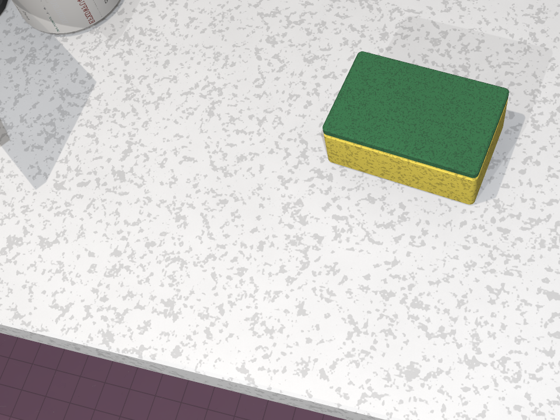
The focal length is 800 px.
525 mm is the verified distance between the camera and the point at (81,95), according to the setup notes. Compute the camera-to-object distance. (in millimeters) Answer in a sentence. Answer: The range from the camera to the point at (81,95) is 525 mm.
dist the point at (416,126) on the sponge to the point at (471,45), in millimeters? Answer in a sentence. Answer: Taking depth into account, the point at (416,126) on the sponge and the point at (471,45) are 96 mm apart.
